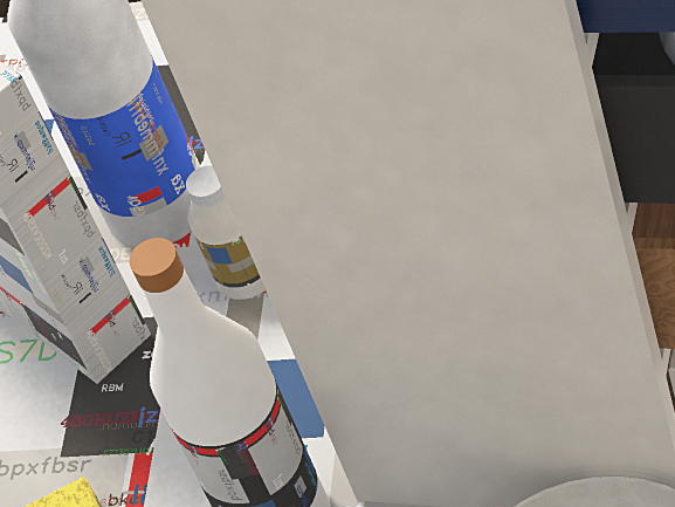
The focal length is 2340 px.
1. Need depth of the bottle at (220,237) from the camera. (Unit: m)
1.74
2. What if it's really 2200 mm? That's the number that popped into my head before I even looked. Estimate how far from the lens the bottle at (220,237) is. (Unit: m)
1.74
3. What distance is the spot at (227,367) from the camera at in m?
1.49
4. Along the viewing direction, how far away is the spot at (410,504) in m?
1.64
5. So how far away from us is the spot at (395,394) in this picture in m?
1.54
